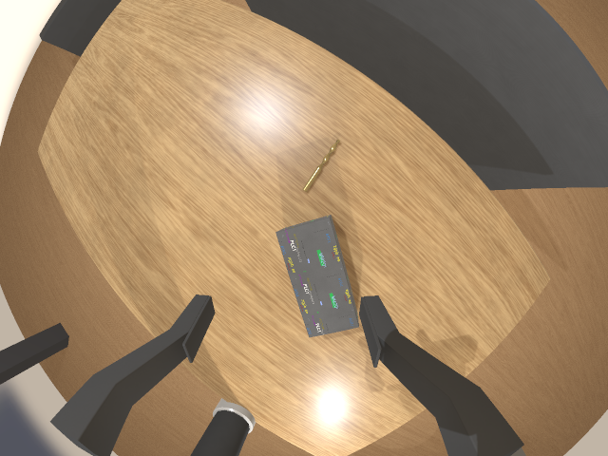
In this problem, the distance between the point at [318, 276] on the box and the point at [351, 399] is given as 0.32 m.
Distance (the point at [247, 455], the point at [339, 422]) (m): 2.131
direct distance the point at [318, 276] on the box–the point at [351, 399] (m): 0.32
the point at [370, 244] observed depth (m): 0.412
